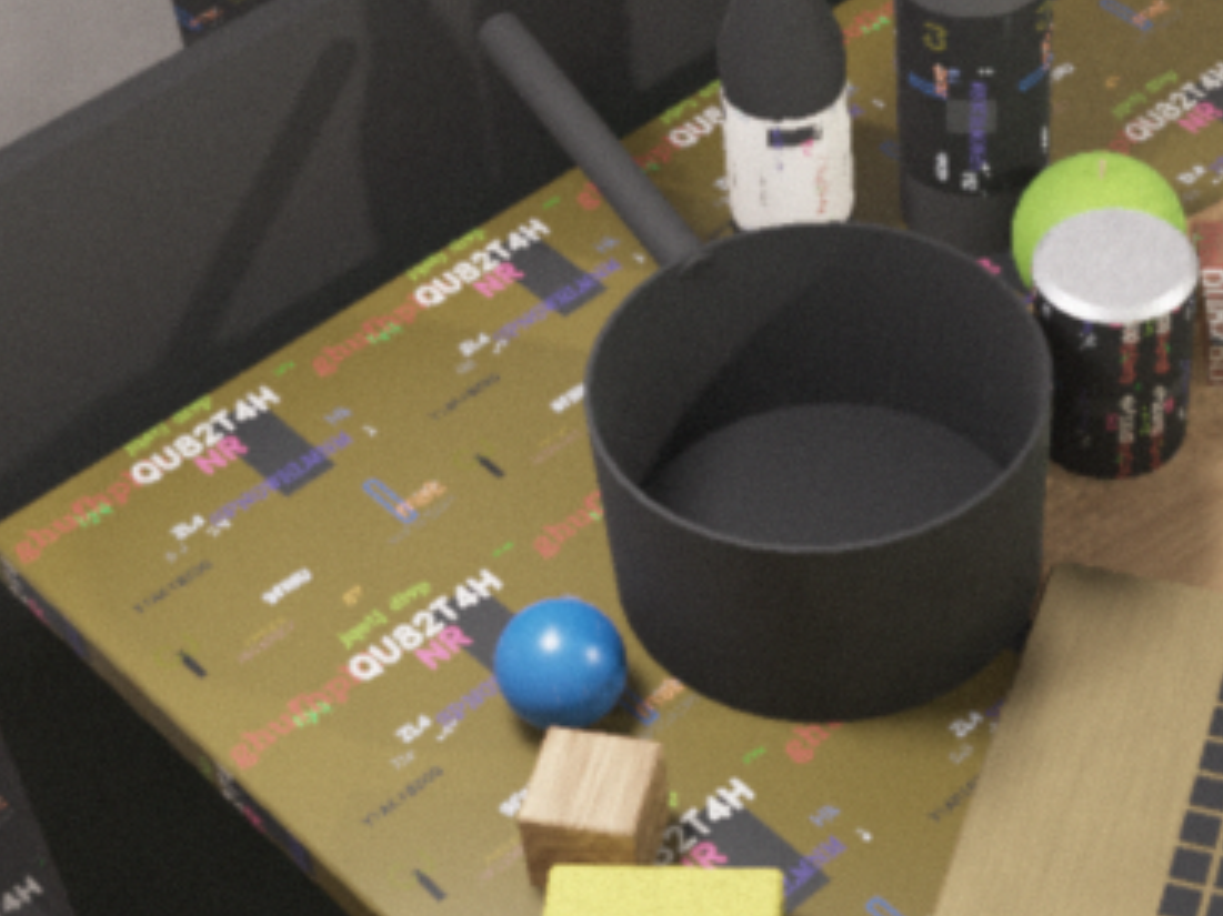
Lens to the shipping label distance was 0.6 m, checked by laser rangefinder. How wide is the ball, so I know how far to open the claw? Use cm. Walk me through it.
Distance ≈ 121.7 cm
Edges: (494, 664), (624, 664)
Apparent size = 624 − 494 = 130 px
Focal length ≈ 2880 px
True size = distance × apparent size ÷ focal length = 121.7 × 130 ÷ 2880 = 5.5 cm
